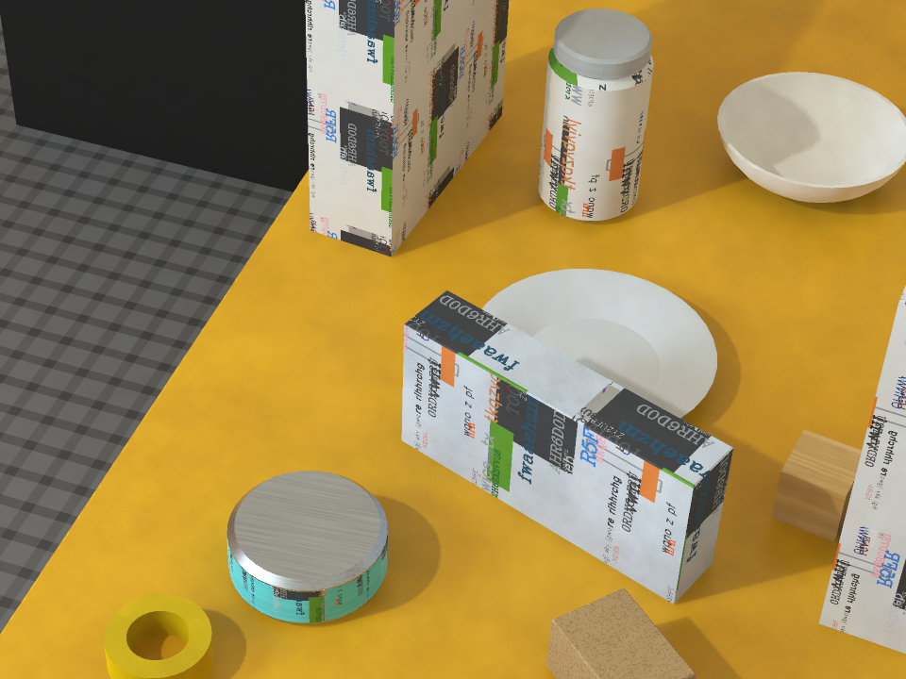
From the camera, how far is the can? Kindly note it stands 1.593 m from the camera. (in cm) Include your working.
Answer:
Depth = 159.3 cm (from the question)
Answer: 159.3 cm
